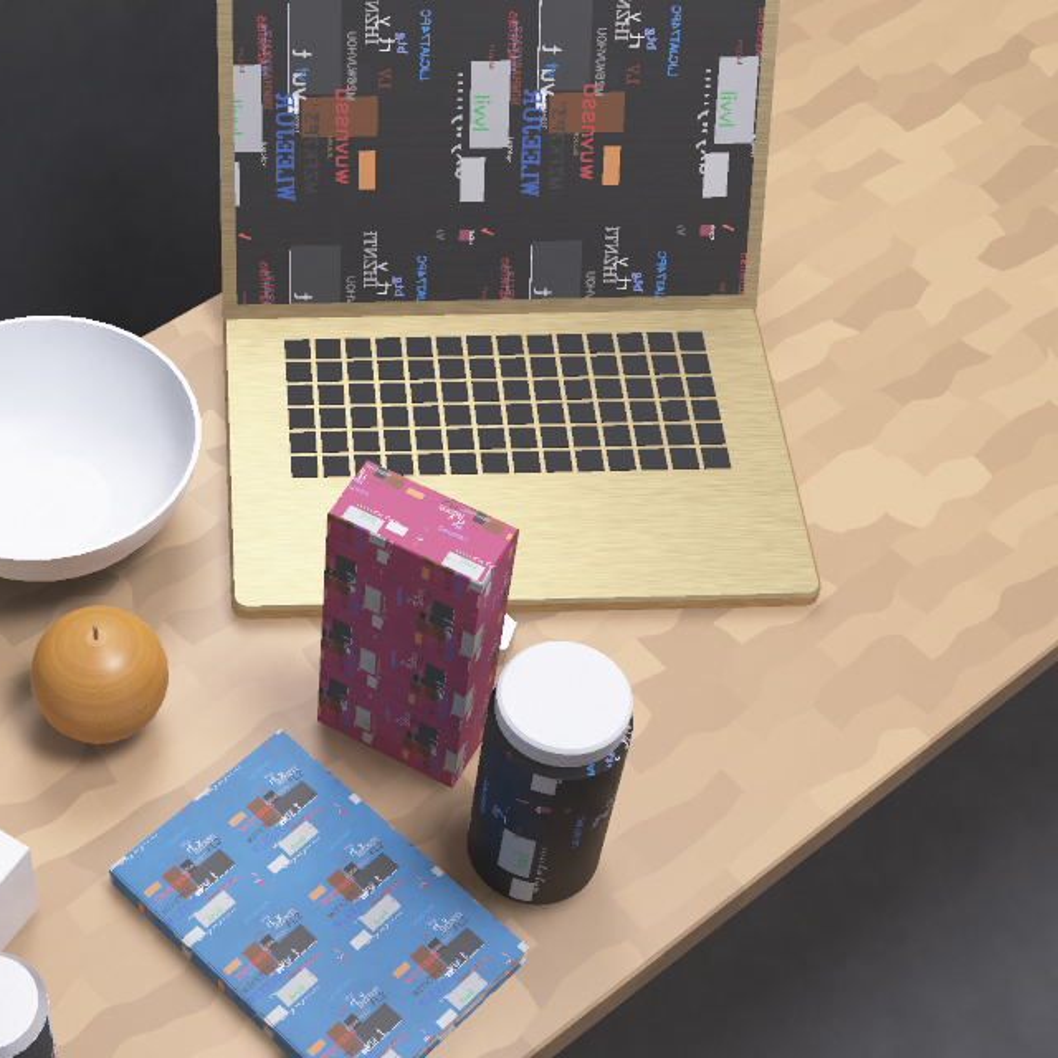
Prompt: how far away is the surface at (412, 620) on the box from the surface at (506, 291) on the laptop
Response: The straight-line distance between the surface at (506, 291) on the laptop and the surface at (412, 620) on the box is 35.7 centimeters.

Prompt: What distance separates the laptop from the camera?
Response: The depth of the laptop is 136 centimeters.

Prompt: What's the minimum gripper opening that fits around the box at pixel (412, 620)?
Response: The true width of the box at pixel (412, 620) is 9.2 centimeters.

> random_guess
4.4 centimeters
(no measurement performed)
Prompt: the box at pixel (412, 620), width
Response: The width of the box at pixel (412, 620) is 9.2 centimeters.

